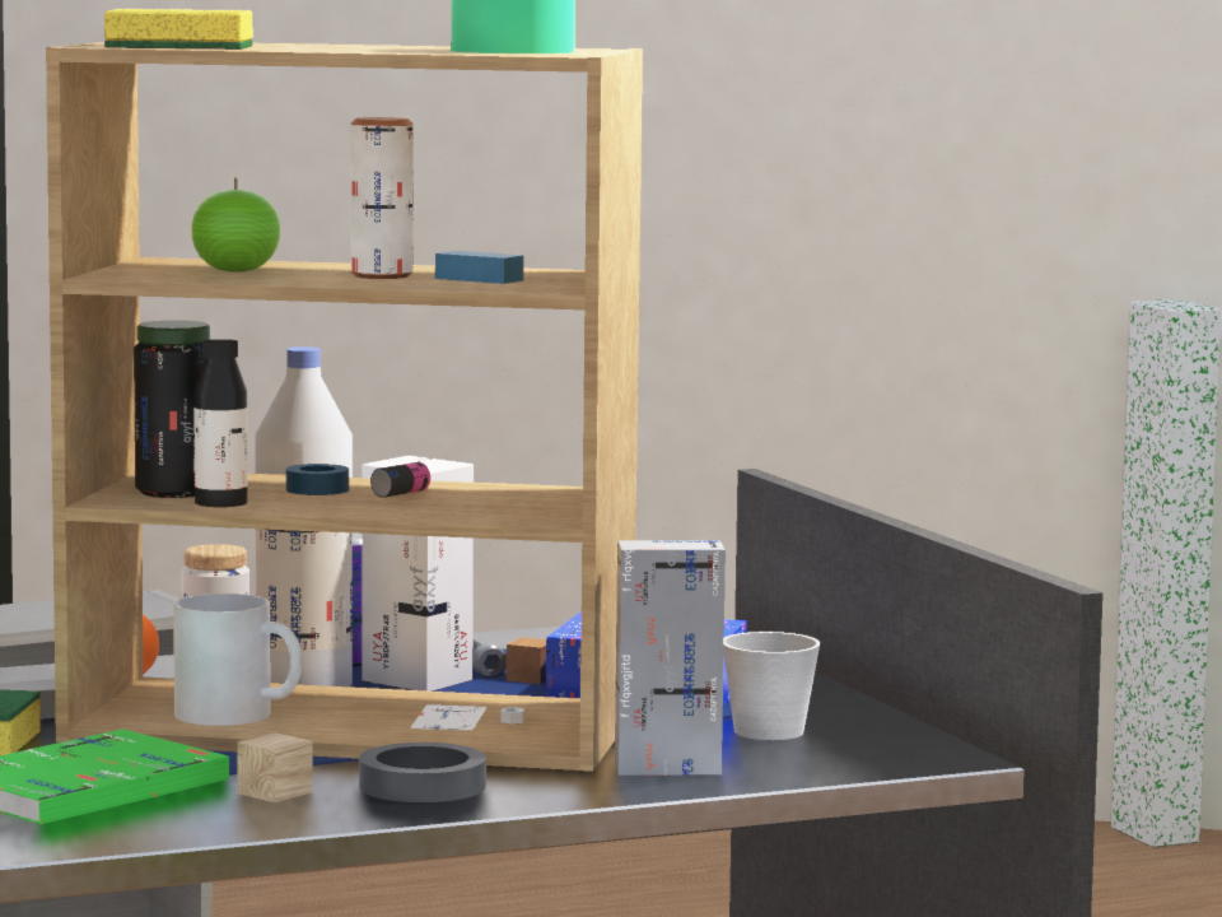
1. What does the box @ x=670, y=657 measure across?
0.09 m
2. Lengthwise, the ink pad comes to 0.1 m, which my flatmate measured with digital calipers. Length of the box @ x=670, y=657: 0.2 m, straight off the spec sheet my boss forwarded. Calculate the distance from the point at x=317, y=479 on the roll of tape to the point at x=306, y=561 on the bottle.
0.15 m
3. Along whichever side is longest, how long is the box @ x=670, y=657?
0.2 m
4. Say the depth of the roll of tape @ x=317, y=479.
2.9 m
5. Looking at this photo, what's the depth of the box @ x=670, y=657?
2.76 m
